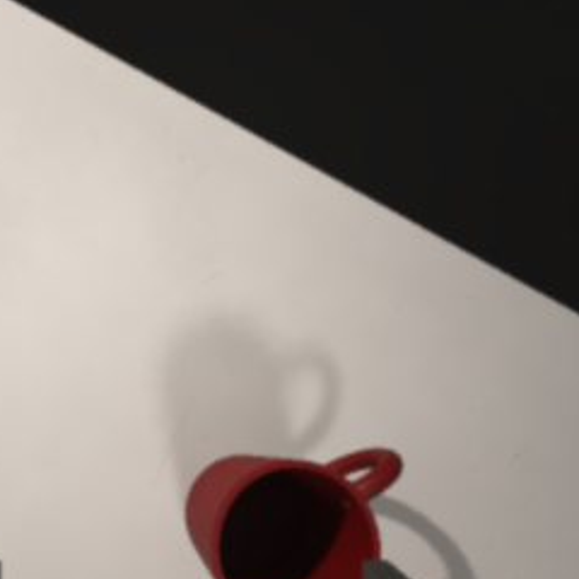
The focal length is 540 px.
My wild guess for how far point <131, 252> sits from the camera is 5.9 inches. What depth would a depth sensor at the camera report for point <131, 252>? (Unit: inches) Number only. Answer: 12.3
